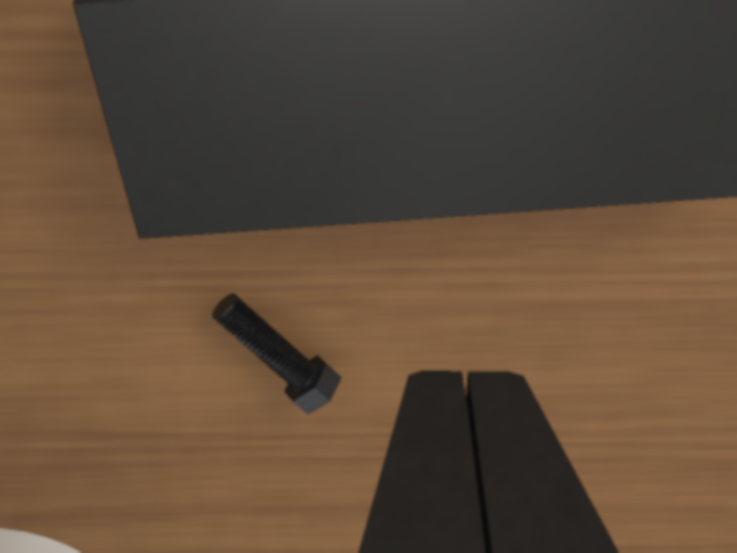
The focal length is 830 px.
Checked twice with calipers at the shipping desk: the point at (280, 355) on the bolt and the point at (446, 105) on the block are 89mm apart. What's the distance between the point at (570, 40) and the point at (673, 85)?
23mm.
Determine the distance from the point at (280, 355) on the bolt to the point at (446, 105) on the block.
89mm.
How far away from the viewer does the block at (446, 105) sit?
161mm.
